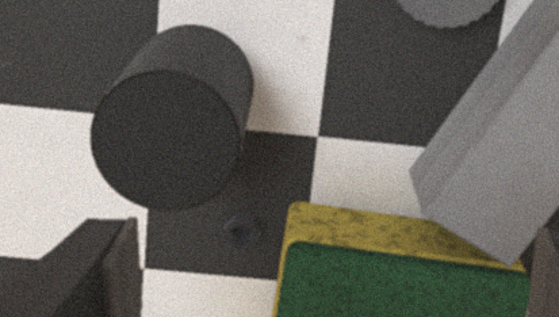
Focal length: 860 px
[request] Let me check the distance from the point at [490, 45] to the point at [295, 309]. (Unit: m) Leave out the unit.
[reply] 0.093
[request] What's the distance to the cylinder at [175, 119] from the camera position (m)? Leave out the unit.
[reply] 0.2
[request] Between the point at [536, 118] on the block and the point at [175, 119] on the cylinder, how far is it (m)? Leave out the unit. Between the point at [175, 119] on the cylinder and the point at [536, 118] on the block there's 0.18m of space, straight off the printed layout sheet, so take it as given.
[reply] 0.18
